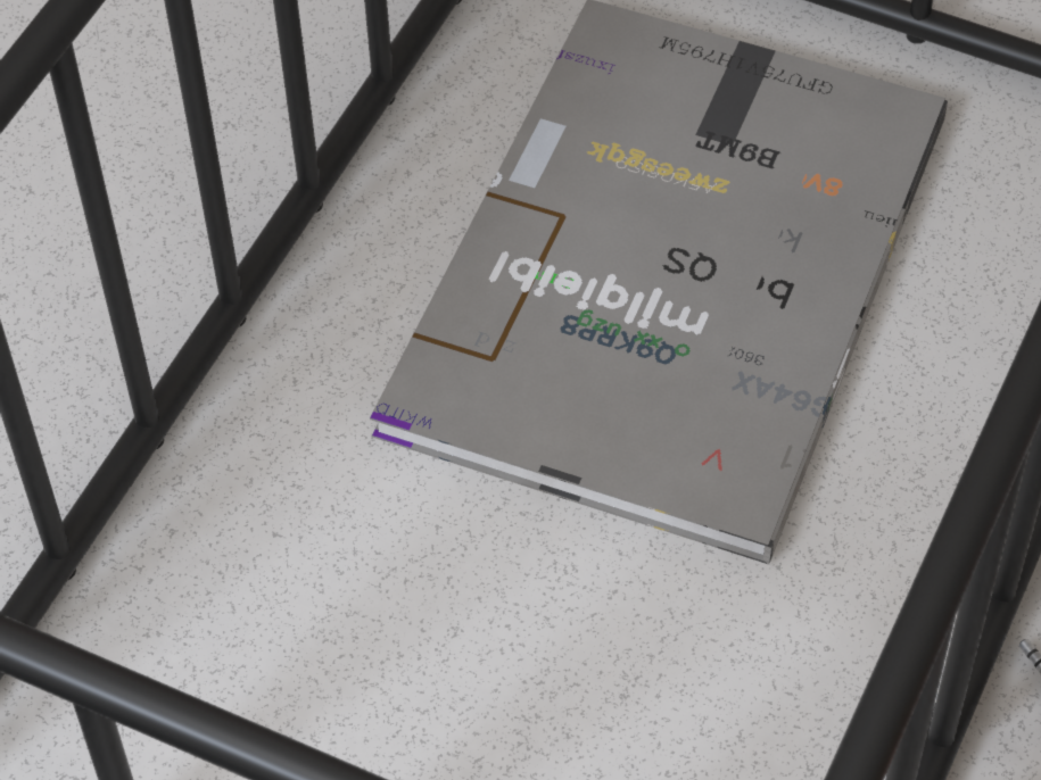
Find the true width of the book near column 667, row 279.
About 12.6 cm.

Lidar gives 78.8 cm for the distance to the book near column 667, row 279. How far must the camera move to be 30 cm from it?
That comes to 48.8 cm.

